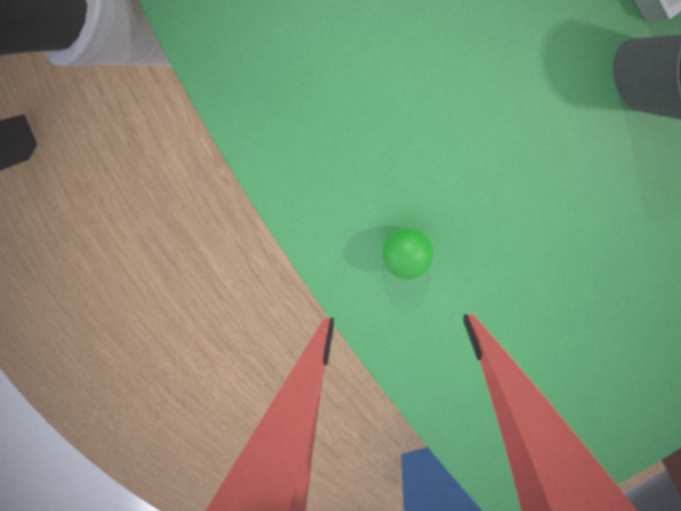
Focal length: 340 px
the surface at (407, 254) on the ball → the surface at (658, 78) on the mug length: 23.4 centimetres
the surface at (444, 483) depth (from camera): 144.5 centimetres
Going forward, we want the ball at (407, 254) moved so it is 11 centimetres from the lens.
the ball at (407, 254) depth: 24.1 centimetres
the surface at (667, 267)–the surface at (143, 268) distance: 164.1 centimetres
